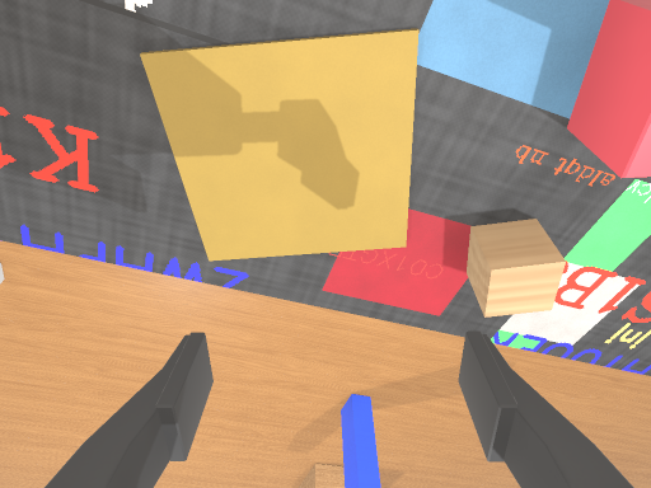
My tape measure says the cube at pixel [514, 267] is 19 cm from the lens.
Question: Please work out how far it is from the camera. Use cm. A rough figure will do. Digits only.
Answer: 19

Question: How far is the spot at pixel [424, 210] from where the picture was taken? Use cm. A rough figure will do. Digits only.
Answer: 21

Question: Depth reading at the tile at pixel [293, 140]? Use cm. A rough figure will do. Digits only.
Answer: 18

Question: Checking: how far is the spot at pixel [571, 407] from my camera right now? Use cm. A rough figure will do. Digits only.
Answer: 165

